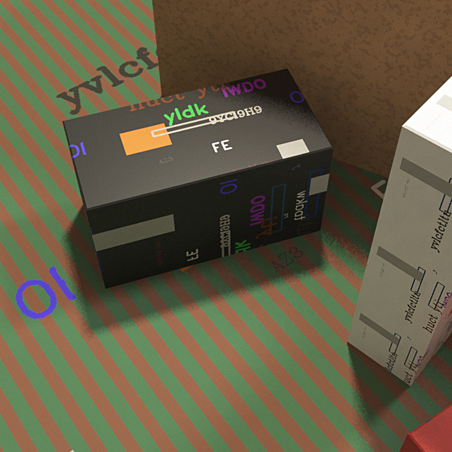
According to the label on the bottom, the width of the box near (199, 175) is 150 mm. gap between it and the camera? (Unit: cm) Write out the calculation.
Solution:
Actual size ≈ 15.0 cm (from the question)
Edges: (83, 205), (328, 140)
Size in pixels = sqrt((328 - 83)^2 + (205 - 140)^2) = 253 px
Focal length ≈ 740 px
Distance from the camera = focal length * actual size / size in pixels = 740 * 15.0 / 253 = 43.9 cm
